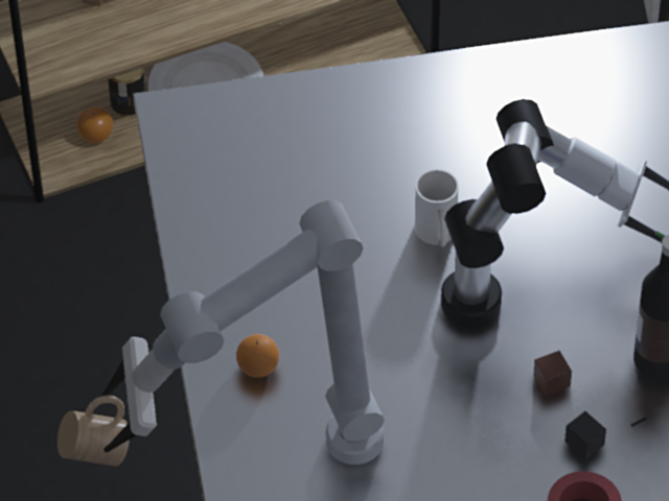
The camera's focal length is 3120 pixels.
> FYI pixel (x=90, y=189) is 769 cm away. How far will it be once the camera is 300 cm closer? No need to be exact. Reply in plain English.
It works out to 469 cm.
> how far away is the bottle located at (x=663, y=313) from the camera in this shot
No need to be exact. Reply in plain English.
It's 586 cm away.
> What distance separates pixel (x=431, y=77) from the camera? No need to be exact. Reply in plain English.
649 cm from the camera.
